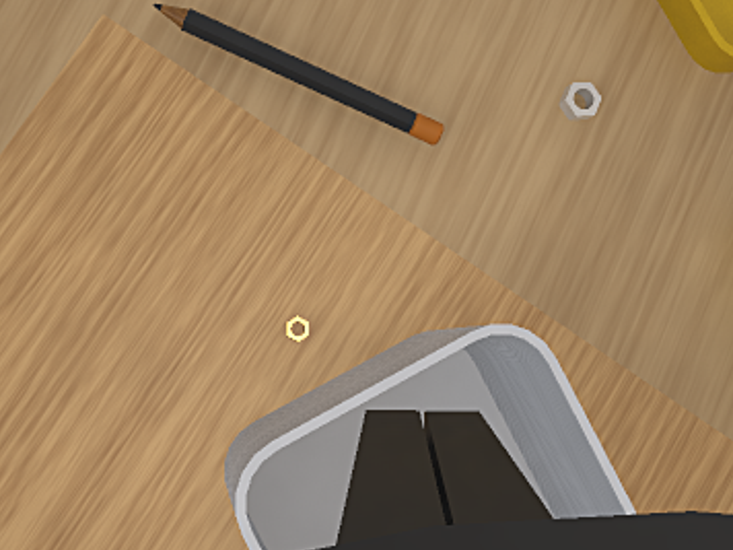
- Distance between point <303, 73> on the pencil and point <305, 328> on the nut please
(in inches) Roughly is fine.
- approx. 4 inches
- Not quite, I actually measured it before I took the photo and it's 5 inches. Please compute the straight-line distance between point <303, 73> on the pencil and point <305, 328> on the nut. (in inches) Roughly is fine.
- 5 inches
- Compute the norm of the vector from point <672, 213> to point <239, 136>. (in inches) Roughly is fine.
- approx. 9 inches
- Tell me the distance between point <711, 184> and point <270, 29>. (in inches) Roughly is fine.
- approx. 10 inches
